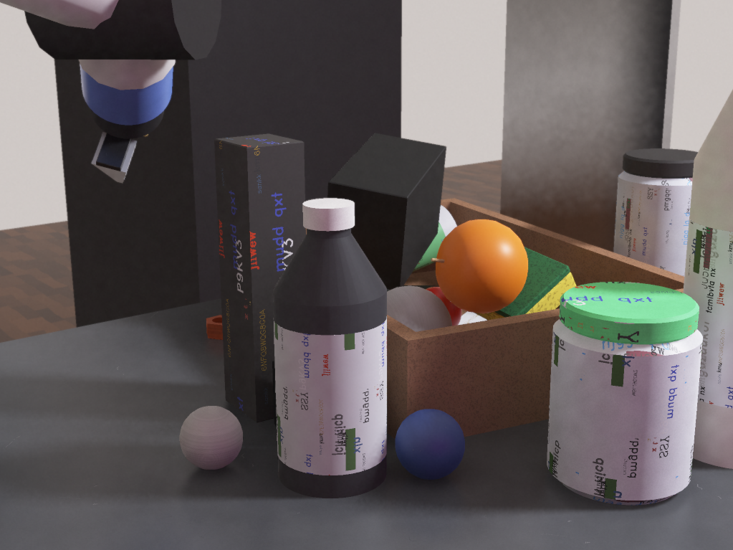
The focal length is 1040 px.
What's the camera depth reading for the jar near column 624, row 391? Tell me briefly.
Close to 58.4 cm.
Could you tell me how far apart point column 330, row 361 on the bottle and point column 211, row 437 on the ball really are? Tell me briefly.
Looks like 9.8 cm.
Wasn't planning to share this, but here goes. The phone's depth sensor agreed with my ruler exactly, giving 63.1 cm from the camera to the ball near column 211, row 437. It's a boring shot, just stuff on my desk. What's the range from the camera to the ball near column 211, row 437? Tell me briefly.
You said it's 63.1 cm.
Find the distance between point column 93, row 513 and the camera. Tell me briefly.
59.8 cm.
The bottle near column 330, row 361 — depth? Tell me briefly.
It's 59.2 cm away.
